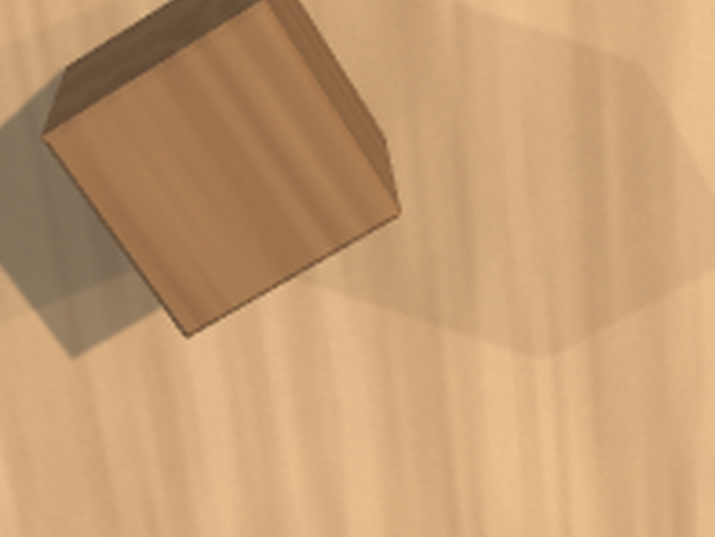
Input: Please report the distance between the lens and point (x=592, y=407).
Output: I'd say 212 mm.
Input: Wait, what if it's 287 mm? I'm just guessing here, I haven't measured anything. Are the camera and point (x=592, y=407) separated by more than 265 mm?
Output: nope
